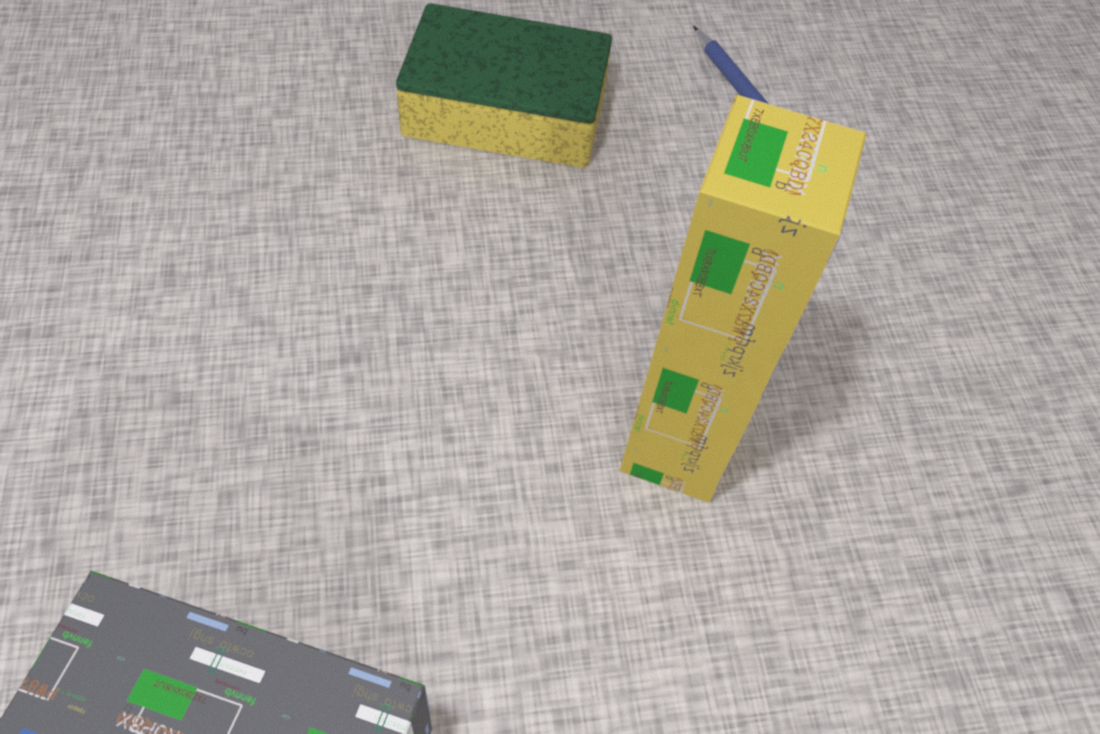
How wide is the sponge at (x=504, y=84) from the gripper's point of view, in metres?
For the sponge at (x=504, y=84), the width is 0.081 metres.

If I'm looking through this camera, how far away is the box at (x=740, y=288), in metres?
The box at (x=740, y=288) is at a depth of 0.32 metres.

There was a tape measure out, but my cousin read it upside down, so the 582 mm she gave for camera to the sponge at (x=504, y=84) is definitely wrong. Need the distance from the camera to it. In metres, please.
The sponge at (x=504, y=84) has a depth from the camera of 0.531 metres.

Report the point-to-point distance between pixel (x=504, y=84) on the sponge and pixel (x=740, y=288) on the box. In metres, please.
Going straight from pixel (x=504, y=84) on the sponge to pixel (x=740, y=288) on the box covers 0.263 metres.

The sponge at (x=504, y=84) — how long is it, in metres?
The span of the sponge at (x=504, y=84) along its longest direction is 0.113 metres.

